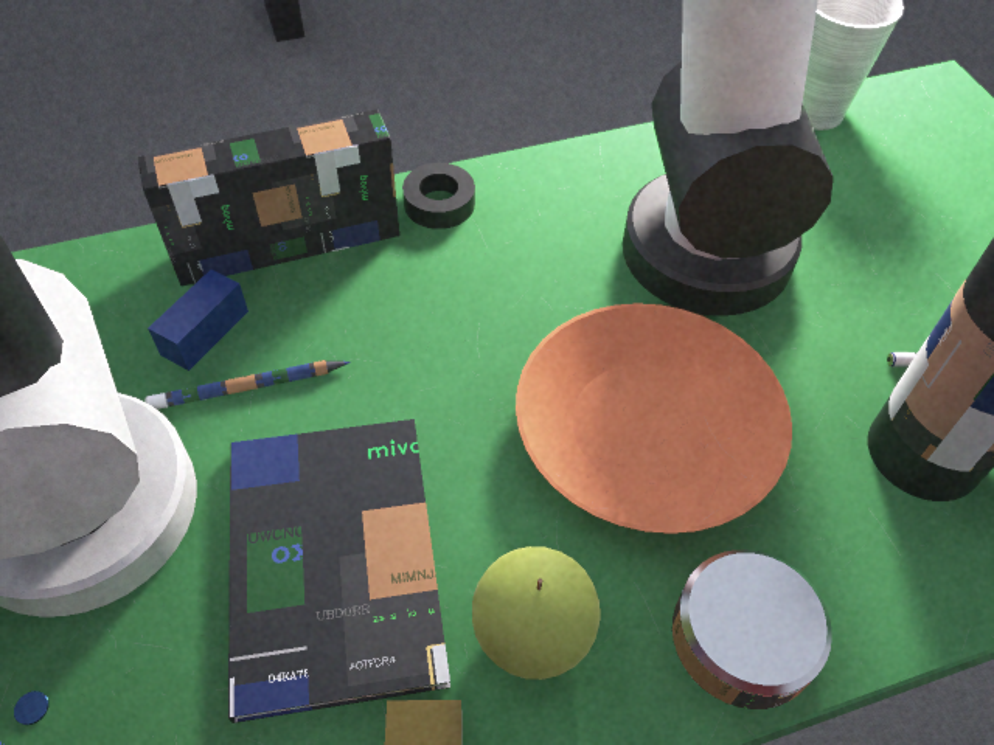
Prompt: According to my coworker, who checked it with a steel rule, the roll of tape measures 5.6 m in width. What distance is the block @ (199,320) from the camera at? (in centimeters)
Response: About 62.8 cm.

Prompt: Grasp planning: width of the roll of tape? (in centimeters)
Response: I think there's been a mix-up: it looks like 5.6 cm, not 5.6 m.

